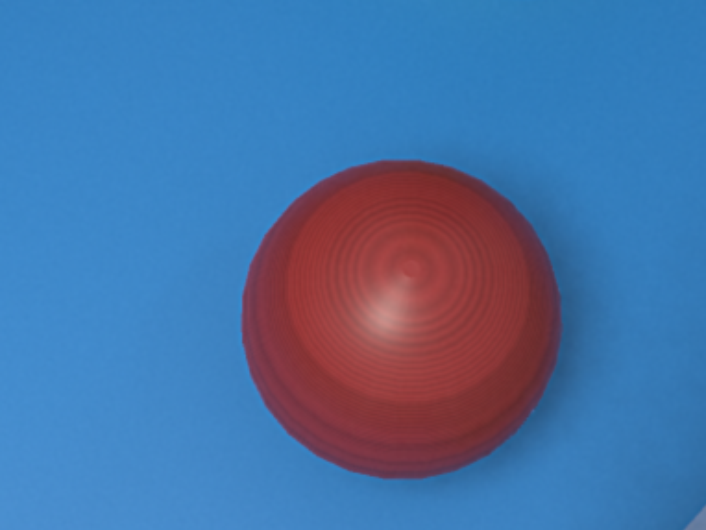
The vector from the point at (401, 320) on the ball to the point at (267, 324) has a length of 2.3 cm.
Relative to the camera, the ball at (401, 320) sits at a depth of 26 cm.
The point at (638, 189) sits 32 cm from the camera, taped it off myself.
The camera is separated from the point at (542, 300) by 27.1 cm.
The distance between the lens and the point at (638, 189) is 32 cm.
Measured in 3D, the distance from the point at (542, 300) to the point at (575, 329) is 4.2 cm.
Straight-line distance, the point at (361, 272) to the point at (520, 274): 2.4 cm.
